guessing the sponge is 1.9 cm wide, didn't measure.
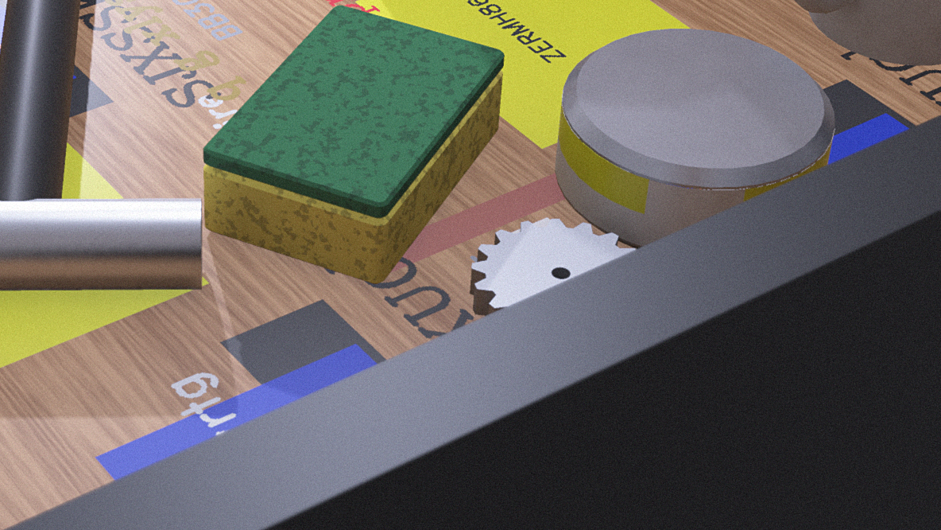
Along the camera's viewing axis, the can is 67.3 cm out.
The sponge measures 6.7 cm across.
